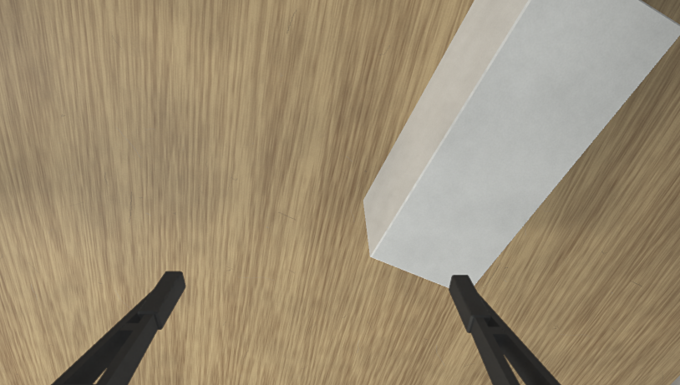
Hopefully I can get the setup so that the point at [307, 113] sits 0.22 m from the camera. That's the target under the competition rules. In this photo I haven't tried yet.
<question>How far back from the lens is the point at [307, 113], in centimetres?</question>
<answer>The depth is 23.5 centimeters.</answer>
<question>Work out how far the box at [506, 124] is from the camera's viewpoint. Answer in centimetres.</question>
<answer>The depth is 16.1 centimeters.</answer>
